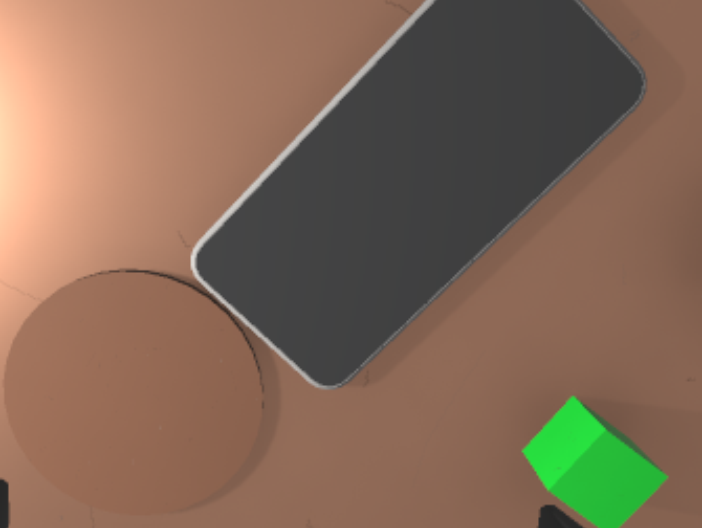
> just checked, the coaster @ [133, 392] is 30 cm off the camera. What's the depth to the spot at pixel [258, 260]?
Depth: 28.6 cm.
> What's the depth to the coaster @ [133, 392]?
30 cm, going by the figure you gave.
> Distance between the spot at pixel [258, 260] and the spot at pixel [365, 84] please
I get 8.2 cm.
